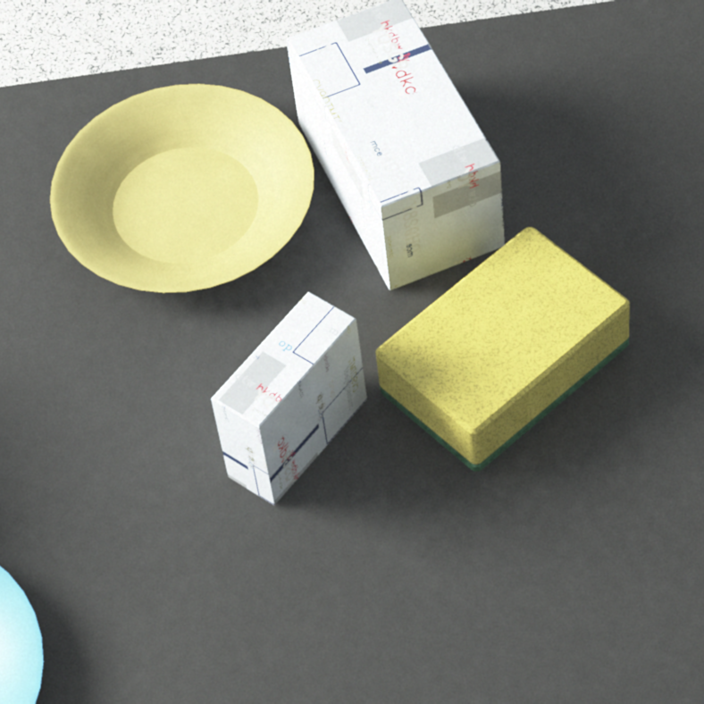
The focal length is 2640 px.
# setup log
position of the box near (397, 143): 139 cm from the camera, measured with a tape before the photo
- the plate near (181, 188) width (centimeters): 15
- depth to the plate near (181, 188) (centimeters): 148
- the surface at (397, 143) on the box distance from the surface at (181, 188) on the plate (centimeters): 15
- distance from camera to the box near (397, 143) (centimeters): 139
